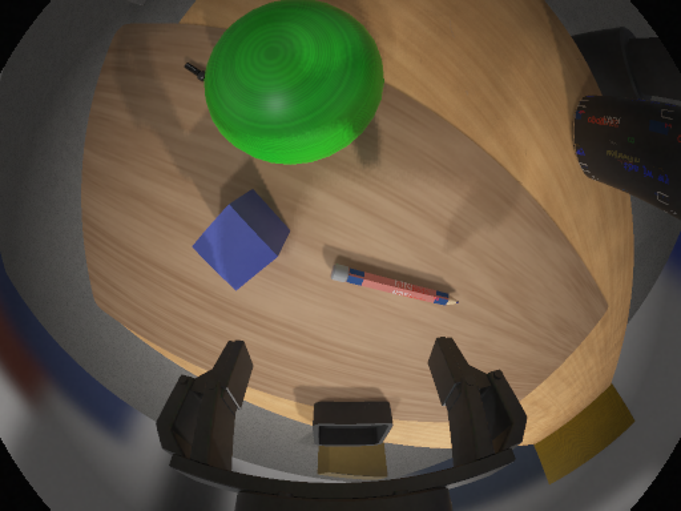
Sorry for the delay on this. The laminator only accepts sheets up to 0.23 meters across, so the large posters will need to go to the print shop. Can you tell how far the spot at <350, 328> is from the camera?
0.181 meters.
